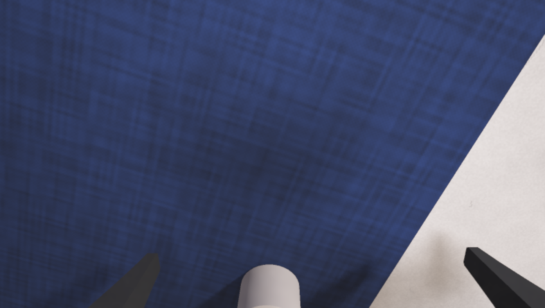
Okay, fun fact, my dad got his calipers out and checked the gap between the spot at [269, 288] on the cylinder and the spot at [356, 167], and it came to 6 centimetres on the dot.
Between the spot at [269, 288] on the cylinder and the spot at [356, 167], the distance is 6 centimetres.
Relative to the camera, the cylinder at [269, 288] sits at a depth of 13 centimetres.
